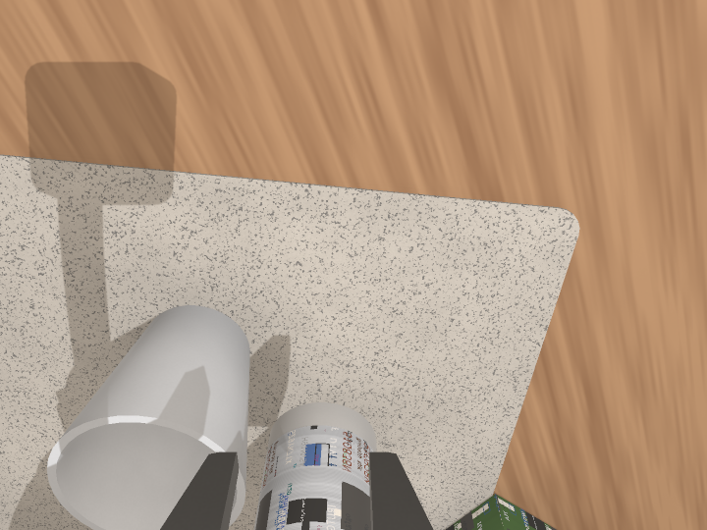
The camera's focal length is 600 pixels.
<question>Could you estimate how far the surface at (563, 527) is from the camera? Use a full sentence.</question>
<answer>The depth of the surface at (563, 527) is 33.9 centimeters.</answer>
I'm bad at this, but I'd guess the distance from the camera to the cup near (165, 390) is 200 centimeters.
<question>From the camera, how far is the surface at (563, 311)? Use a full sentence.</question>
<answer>The camera is separated from the surface at (563, 311) by 26.3 centimeters.</answer>
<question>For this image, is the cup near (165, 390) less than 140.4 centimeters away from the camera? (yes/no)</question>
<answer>Yes</answer>
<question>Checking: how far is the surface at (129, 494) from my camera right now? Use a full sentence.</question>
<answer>The camera is separated from the surface at (129, 494) by 23.3 centimeters.</answer>
